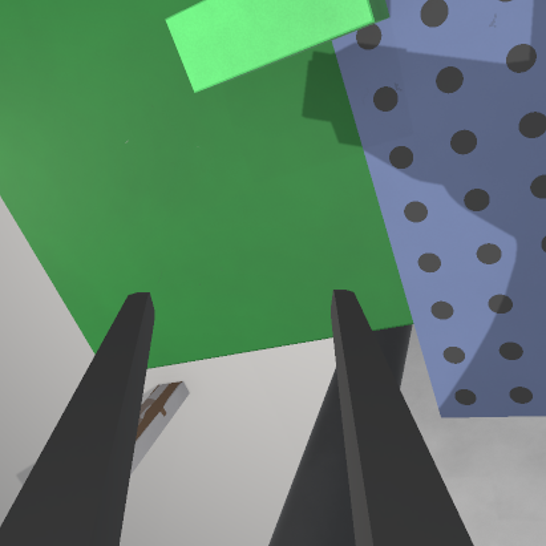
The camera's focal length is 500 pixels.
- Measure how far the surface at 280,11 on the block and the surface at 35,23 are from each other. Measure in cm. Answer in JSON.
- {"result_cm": 15}
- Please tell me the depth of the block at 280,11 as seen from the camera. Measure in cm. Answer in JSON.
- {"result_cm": 16.8}
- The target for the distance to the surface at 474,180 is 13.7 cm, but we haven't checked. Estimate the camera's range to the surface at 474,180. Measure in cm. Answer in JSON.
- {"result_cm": 20.8}
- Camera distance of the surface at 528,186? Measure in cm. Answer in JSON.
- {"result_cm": 20.2}
